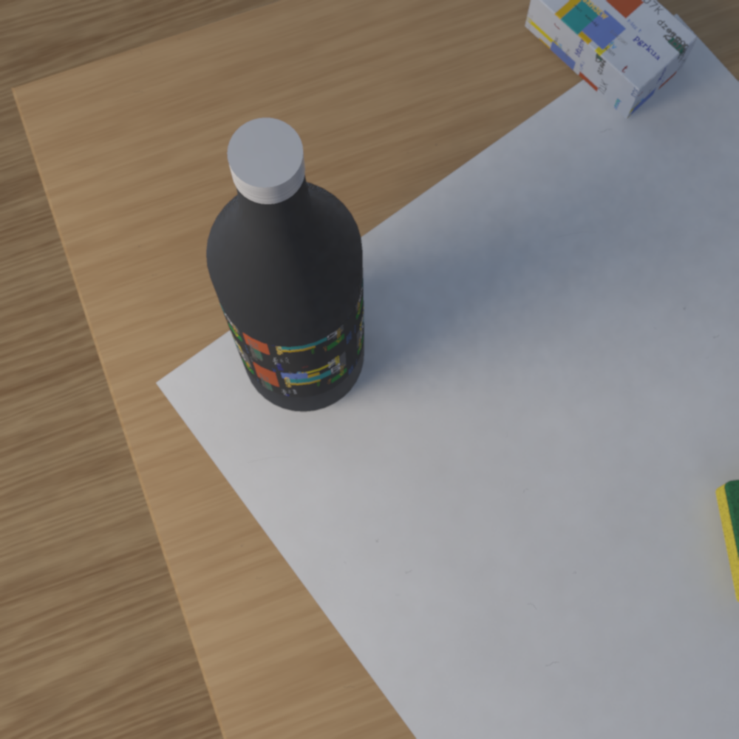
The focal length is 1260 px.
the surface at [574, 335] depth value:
31.2 inches
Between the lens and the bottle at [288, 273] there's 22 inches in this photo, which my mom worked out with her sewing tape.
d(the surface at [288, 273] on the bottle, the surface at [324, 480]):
8.8 inches
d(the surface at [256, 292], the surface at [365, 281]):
8.7 inches
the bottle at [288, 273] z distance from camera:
22 inches
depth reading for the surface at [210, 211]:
31.4 inches
